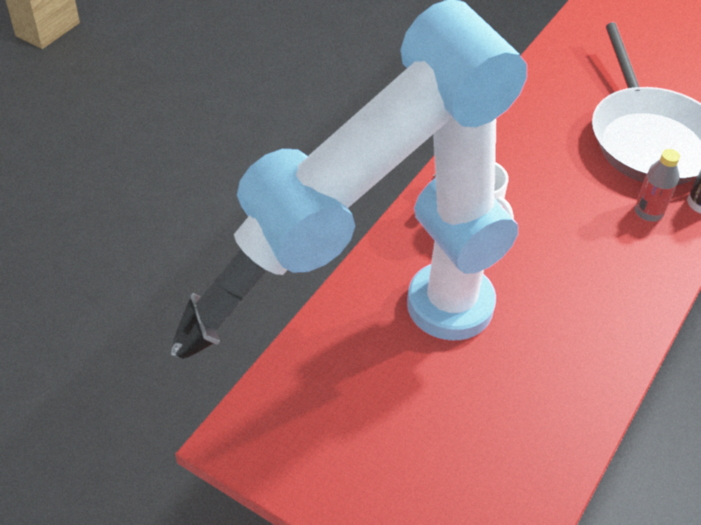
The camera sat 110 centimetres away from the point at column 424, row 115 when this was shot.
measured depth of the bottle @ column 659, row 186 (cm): 158.5
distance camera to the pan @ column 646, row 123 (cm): 180.2
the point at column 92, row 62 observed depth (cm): 297.3
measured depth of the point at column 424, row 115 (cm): 110
